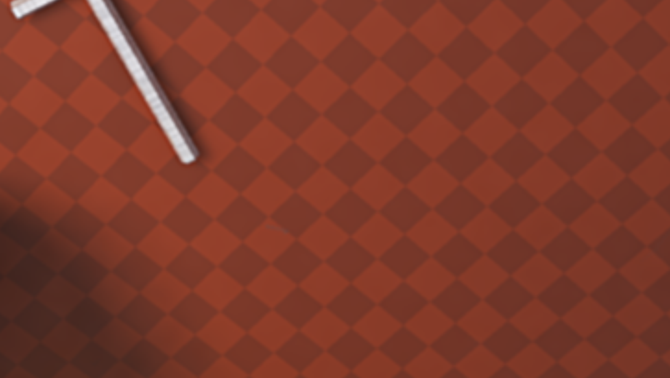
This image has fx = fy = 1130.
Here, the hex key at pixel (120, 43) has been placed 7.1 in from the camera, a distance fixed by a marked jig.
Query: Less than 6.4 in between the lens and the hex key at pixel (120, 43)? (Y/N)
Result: N
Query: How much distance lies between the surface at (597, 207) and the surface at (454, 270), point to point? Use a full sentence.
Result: The straight-line distance between the surface at (597, 207) and the surface at (454, 270) is 1.1 in.
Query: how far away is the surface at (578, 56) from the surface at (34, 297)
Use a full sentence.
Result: Taking depth into account, the surface at (34, 297) and the surface at (578, 56) are 4.1 in apart.
